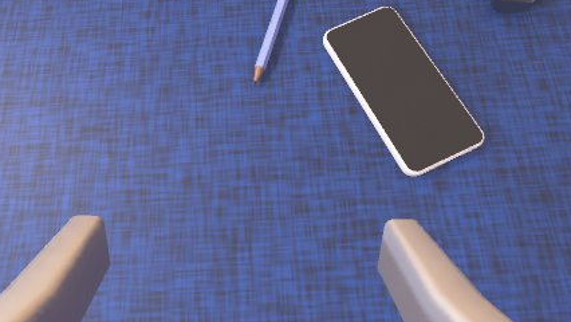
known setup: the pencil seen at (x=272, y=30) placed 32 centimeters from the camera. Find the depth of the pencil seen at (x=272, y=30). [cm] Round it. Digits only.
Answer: 32
